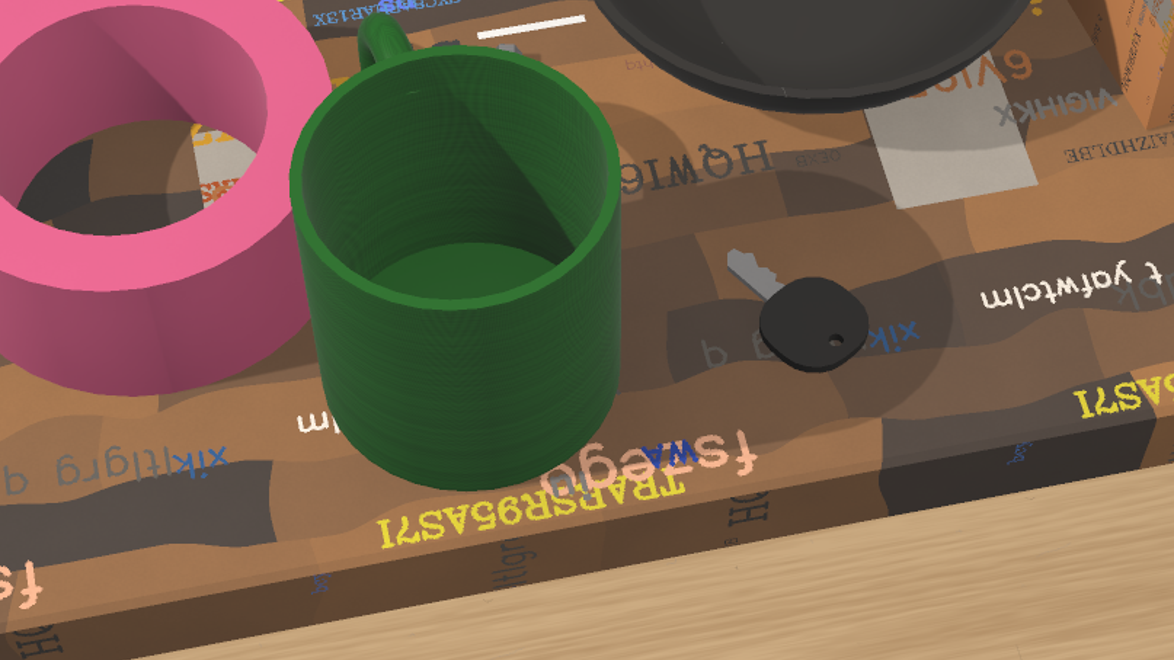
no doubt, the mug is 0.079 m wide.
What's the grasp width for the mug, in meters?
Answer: 0.079
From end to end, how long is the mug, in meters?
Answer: 0.116
